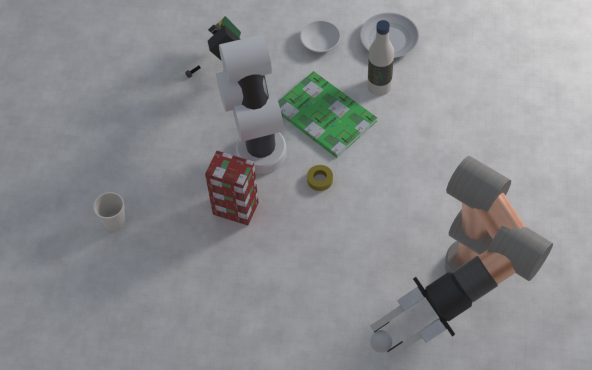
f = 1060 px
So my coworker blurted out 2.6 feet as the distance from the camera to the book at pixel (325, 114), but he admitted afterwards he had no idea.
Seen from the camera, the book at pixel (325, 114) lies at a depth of 8.4 feet.
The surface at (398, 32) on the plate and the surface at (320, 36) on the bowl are 0.7 feet apart.
